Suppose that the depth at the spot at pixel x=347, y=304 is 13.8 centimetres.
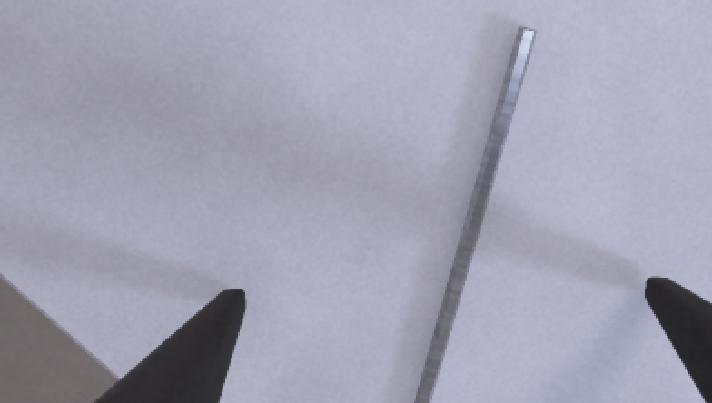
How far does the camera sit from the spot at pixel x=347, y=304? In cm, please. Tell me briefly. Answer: Depth: 13.8 centimetres.
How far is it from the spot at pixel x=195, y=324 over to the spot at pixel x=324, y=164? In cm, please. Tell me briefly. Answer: 3.3 centimetres
